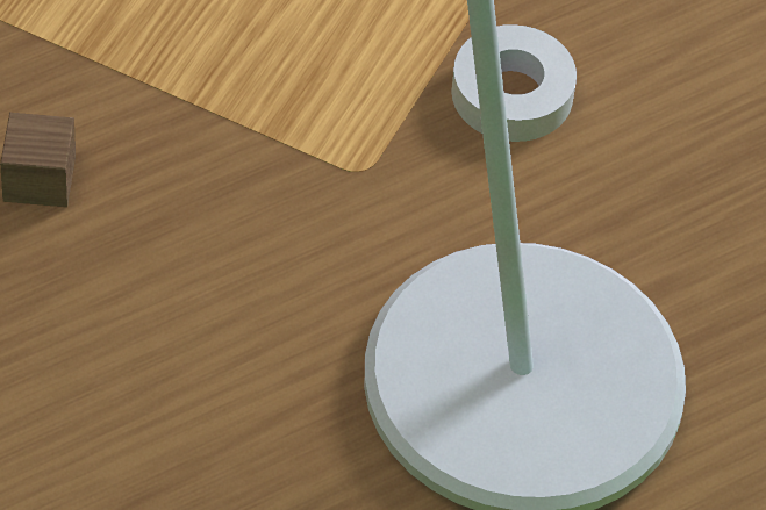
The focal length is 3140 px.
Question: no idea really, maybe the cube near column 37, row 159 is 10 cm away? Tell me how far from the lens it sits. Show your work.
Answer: Actual size ≈ 3.8 cm
Edges: (2, 156), (74, 162)
Apparent size = √((74 - 2)² + (162 - 156)²) = 72 px
Depth = focal length · actual size / apparent size = 3140 · 3.8 / 72 = 165.7 cm
